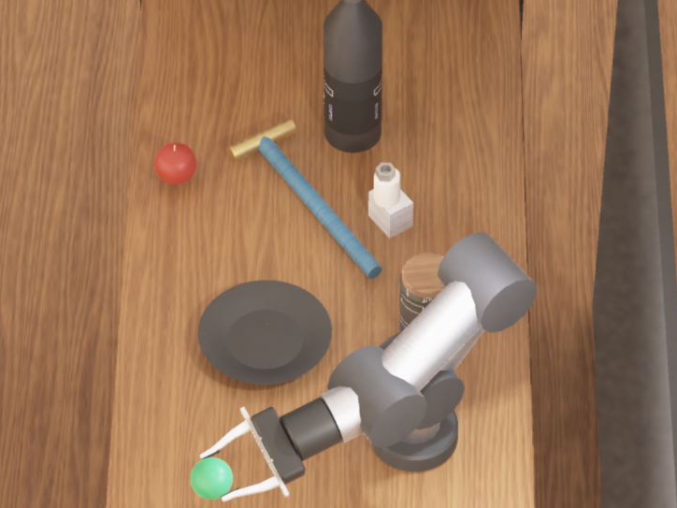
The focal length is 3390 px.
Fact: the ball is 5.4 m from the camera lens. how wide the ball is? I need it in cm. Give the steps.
Depth ≈ 540.0 cm (as stated)
Opposite edges: (191, 478), (232, 478)
Size in the image = 232 − 191 = 41 px
Real size = depth × size in the image / focal length = 540.0 × 41 / 3390 = 6.5 cm
